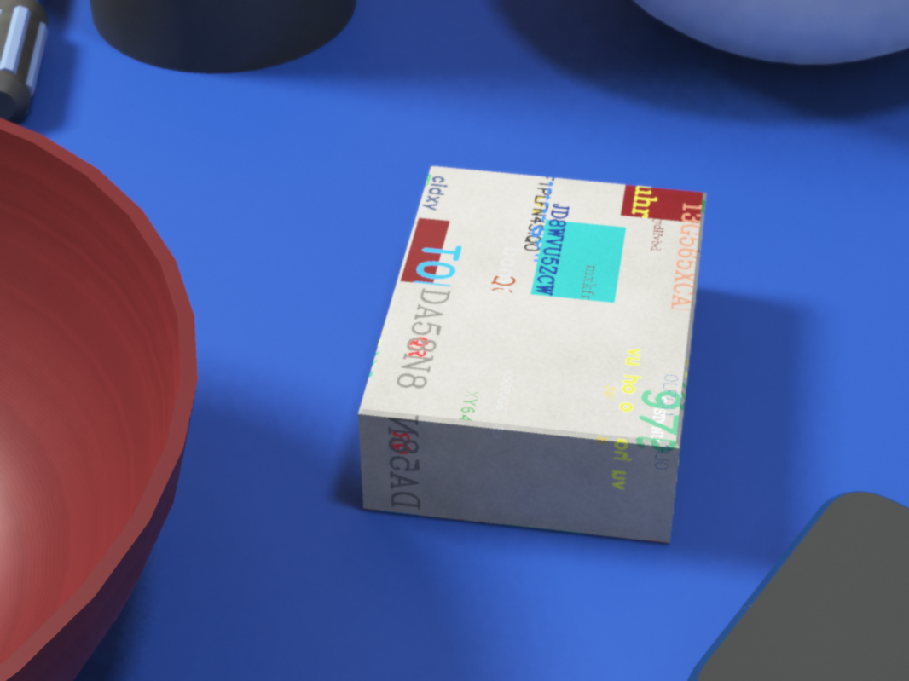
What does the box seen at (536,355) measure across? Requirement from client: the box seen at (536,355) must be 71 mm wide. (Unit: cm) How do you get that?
Depth: about 39.3 cm
Edge pixels: (381, 335), (688, 367)
Span in pixels = sqrt((688 - 381)^2 + (367 - 335)^2) = 309 px
Focal length: about 1900 px
Real span = depth * span in pixels / focal length = 39.3 * 309 / 1900 = 6.4 cm
